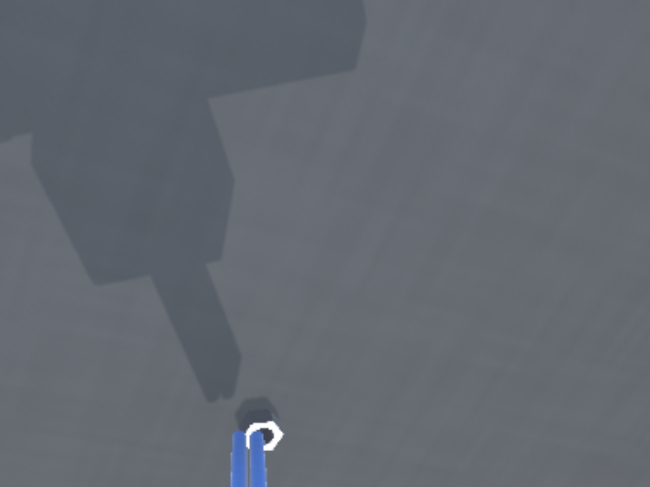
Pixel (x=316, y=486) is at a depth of 19.6 cm.
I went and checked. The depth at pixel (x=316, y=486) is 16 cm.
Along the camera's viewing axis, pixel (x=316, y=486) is 16 cm out.
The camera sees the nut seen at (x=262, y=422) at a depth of 14 cm.
